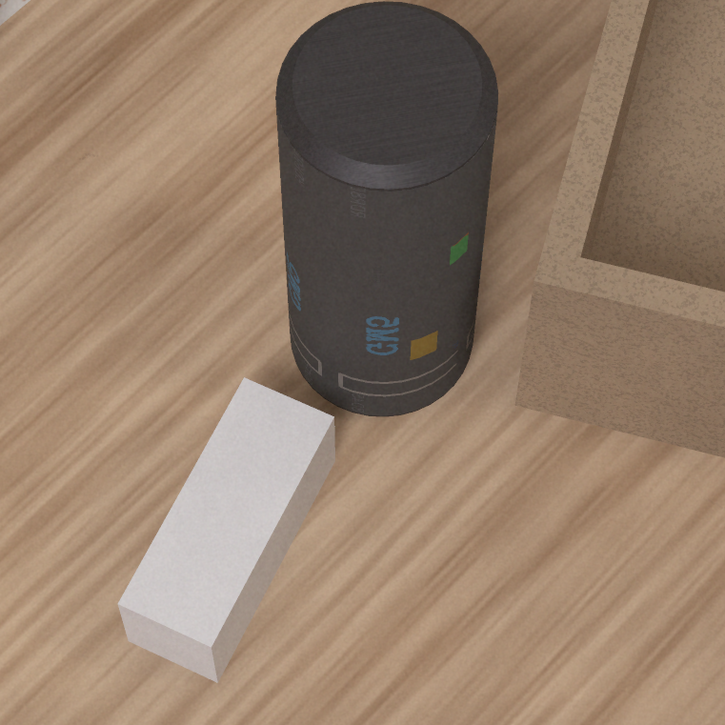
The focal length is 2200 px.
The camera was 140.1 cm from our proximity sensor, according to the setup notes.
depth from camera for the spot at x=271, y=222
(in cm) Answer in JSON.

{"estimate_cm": 65.9}

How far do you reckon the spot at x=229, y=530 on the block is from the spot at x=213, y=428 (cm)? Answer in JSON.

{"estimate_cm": 5.3}

